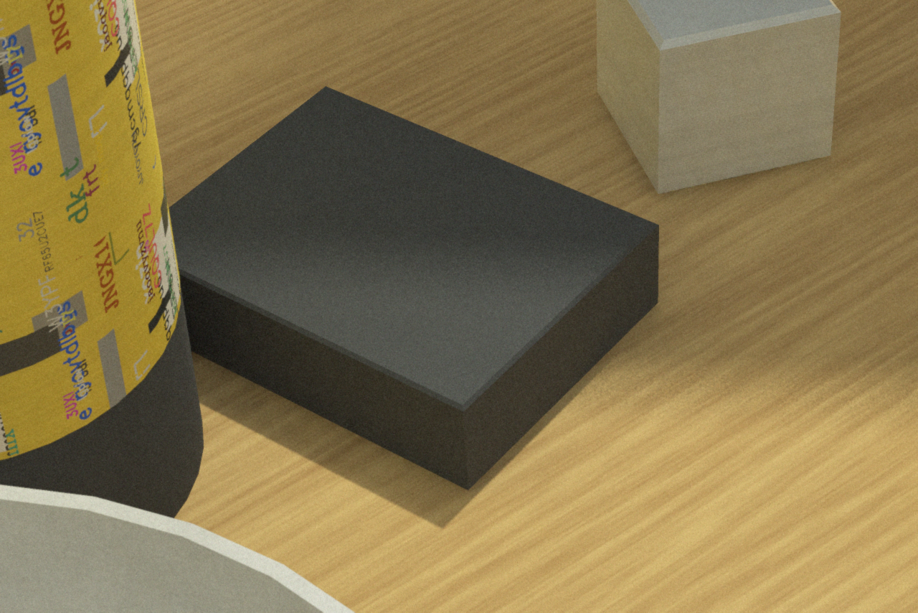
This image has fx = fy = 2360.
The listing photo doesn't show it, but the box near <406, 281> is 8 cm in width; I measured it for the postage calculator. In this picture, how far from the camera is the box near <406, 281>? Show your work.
Physical size = 8.0 cm (from the question)
Edges: (205, 178), (589, 370)
Size in the image = sqrt((589 - 205)^2 + (370 - 178)^2) = 429 px
Distance from the camera = focal length * physical size / size in the image = 2360 * 8.0 / 429 = 44.0 cm
